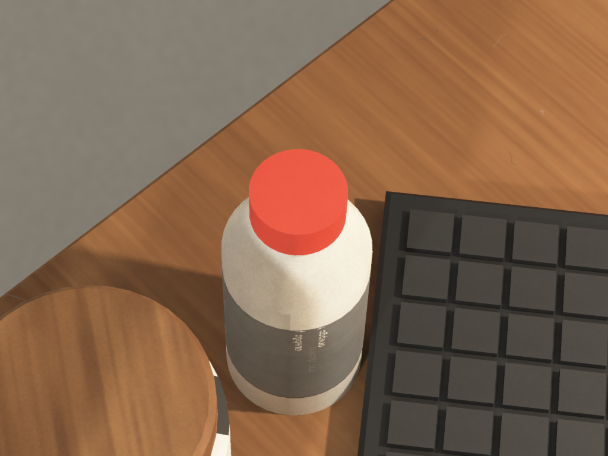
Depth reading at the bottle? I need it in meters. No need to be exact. The bottle sits about 0.55 meters away.
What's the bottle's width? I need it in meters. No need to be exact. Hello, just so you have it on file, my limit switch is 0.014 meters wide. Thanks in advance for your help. My estimate is 0.05 meters.
